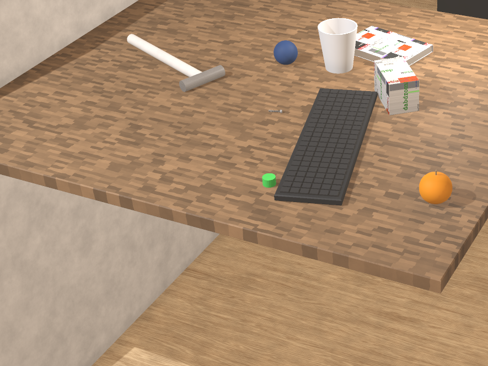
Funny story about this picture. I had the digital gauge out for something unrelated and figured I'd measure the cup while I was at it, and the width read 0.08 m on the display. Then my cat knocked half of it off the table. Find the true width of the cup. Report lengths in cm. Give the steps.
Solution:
Actual span = 8.0 cm (as stated)
There's nothing to calculate: the width is 8.0 cm.
